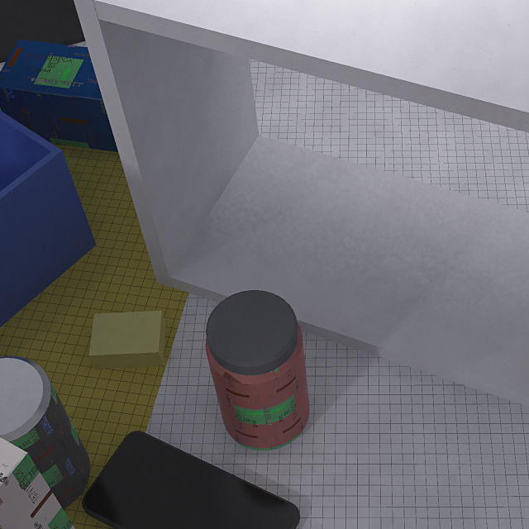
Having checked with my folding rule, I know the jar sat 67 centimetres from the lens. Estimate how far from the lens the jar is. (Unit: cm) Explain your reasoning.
Distance ≈ 67.0 cm (your figure)
So the depth is 67.0 cm.
